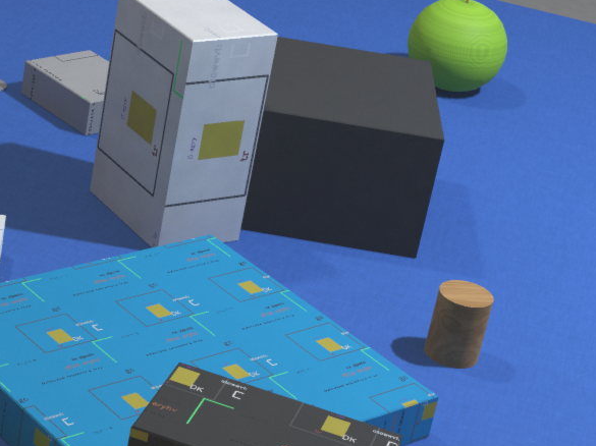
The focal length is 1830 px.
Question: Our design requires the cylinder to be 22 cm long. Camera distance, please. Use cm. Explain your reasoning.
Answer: Real size ≈ 5.4 cm
Edge pixels: (448, 365), (469, 282)
Apparent size = √((469 - 448)² + (365 - 282)²) = 86 px
Distance from the camera = focal length × real size / apparent size = 1830 × 5.4 / 86 = 114.9 cm
